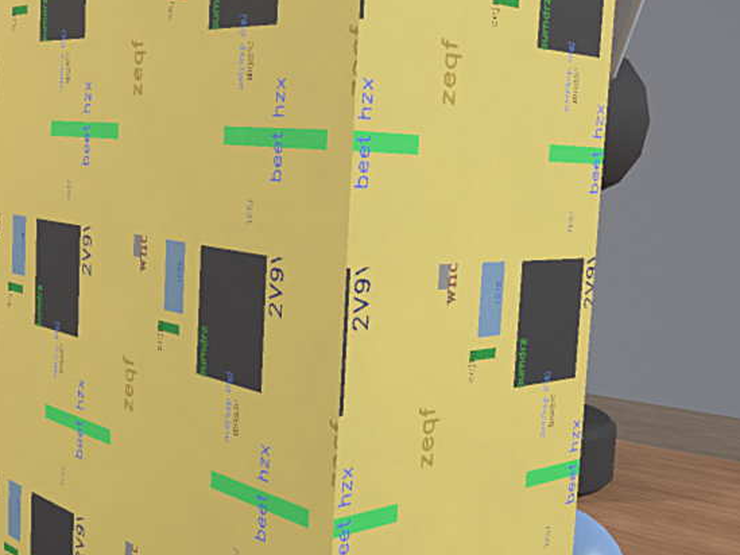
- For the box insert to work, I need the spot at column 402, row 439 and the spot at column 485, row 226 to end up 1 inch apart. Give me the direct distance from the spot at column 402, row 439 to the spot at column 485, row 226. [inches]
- around 1.3 inches
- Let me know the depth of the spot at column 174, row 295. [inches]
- around 6.9 inches
